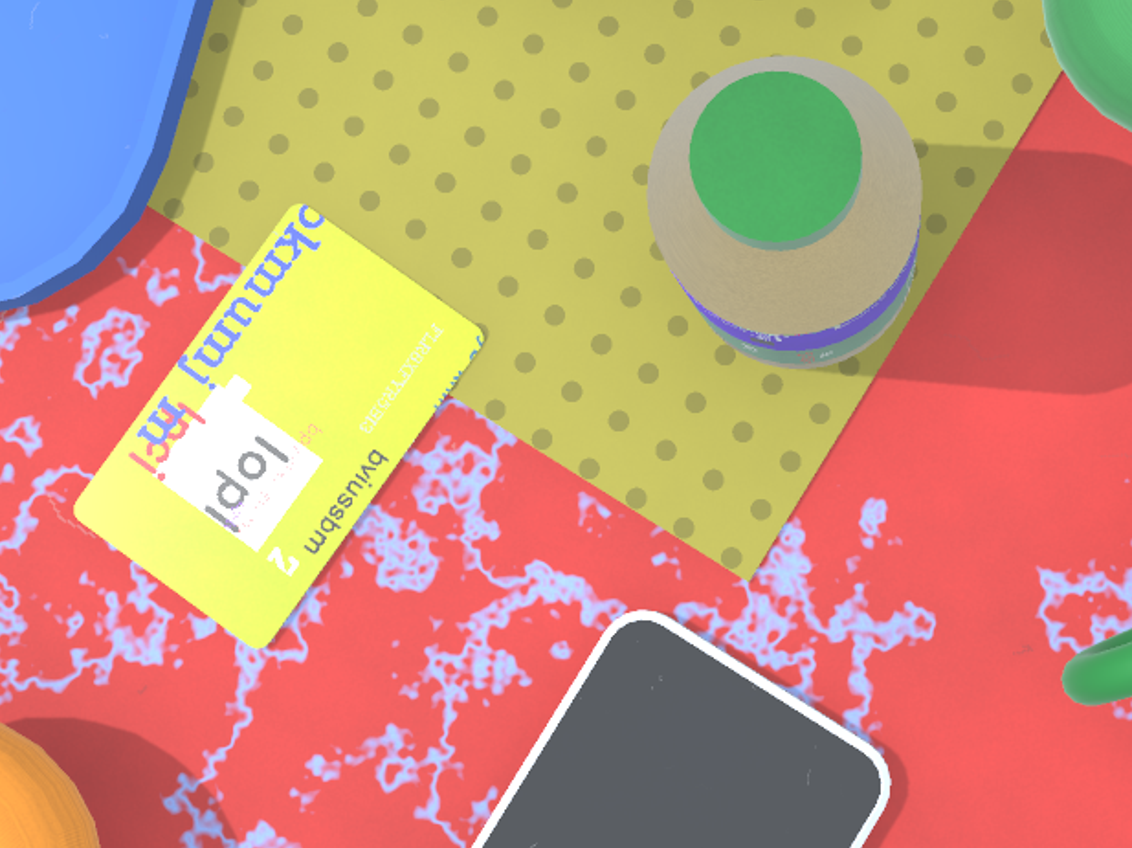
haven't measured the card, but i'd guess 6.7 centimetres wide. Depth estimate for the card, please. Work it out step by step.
Physical span ≈ 5.4 cm
Opposite edges: (182, 355), (375, 495)
Span in the image = √((375 - 182)² + (495 - 355)²) = 238 px
Focal length ≈ 2760 px
Depth = focal length × physical span / span in the image = 2760 × 5.4 / 238 = 62.6 cm
